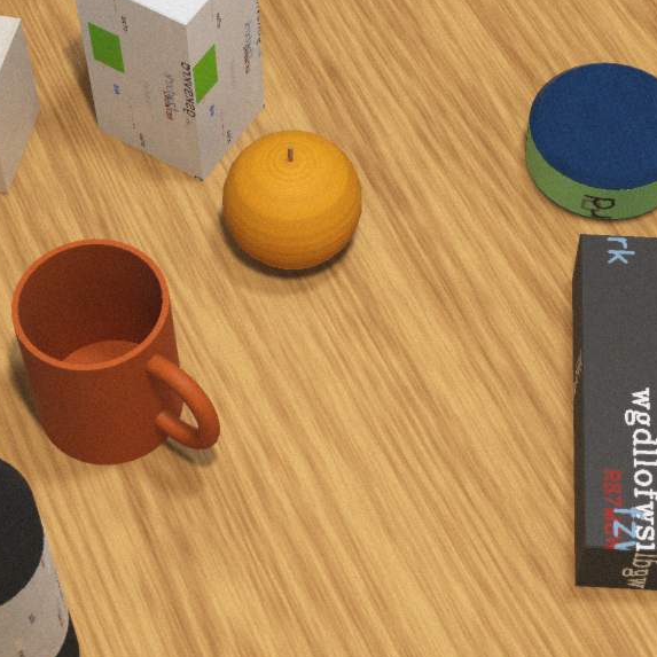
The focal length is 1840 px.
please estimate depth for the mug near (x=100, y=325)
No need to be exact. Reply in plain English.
Approximately 91 centimetres.
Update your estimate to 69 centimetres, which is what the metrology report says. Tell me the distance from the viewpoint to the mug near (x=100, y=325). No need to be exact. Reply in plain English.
The stated value is 69 centimetres.
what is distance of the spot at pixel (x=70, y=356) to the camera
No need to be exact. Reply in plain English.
Depth: 70 centimetres.
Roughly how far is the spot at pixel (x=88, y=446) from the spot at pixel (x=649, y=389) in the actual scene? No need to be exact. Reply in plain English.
Straight line: 20 centimetres.
